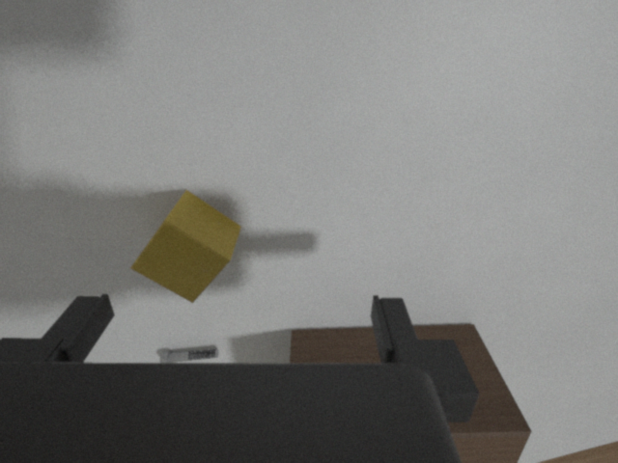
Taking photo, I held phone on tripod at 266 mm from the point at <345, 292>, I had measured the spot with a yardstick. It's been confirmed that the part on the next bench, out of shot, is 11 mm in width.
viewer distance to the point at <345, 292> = 266 mm
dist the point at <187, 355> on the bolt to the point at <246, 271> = 94 mm
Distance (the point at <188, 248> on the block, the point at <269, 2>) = 131 mm
